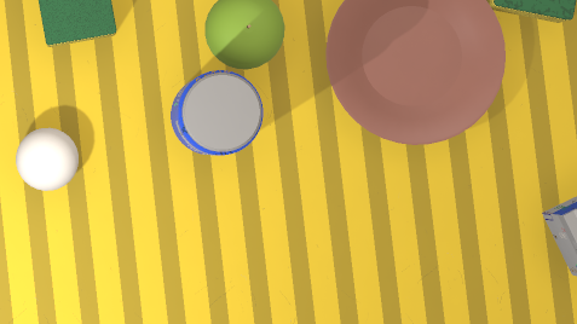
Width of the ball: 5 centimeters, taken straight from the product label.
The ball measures 5 centimeters across.
